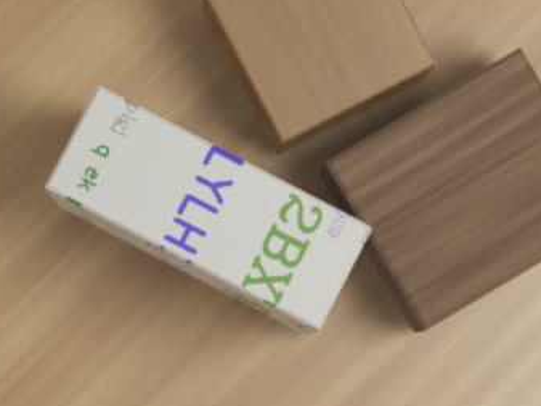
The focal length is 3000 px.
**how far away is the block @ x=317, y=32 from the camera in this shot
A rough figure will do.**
77 cm

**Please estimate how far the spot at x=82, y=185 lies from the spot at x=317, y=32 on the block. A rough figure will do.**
8 cm

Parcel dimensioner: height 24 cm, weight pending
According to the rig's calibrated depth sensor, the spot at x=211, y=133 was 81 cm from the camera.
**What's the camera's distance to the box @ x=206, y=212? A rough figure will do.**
72 cm

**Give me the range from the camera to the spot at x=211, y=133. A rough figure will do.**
81 cm

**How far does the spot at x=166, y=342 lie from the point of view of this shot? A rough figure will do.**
81 cm

